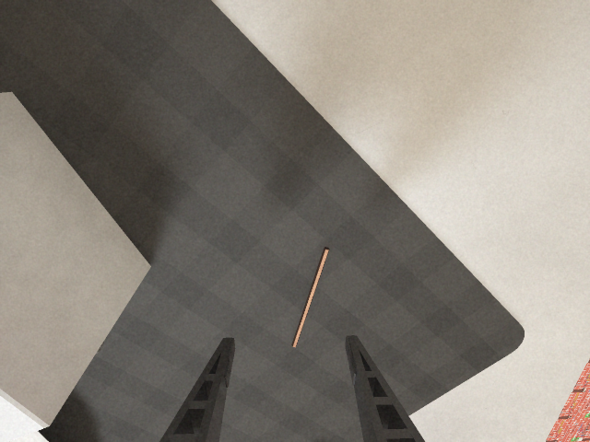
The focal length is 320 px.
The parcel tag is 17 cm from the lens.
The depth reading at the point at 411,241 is 17.3 cm.
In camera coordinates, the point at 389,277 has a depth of 18.3 cm.
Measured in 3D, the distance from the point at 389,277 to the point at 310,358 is 7.6 cm.
